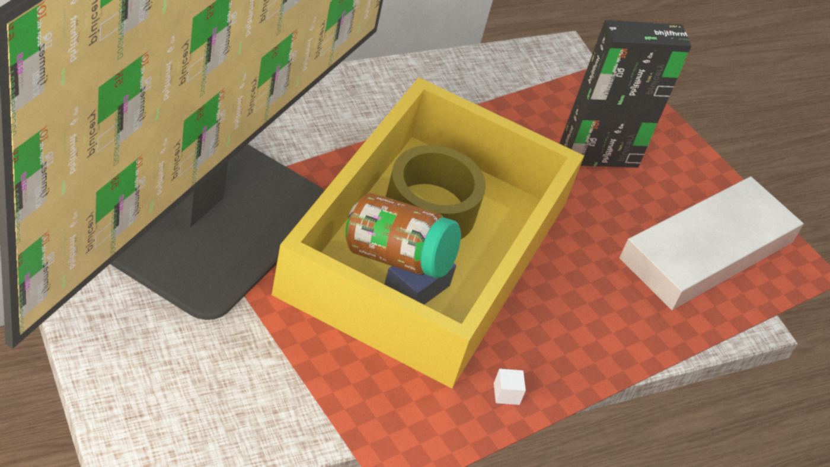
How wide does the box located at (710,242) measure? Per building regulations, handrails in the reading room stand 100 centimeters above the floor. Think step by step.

Depth ≈ 145.8 cm
Opposite edges: (692, 206), (731, 276)
Size in pixels = √((731 - 692)² + (276 - 206)²) = 80 px
Focal length ≈ 1350 px
True size = depth · size in pixels / focal length = 145.8 · 80 / 1350 = 8.6 cm
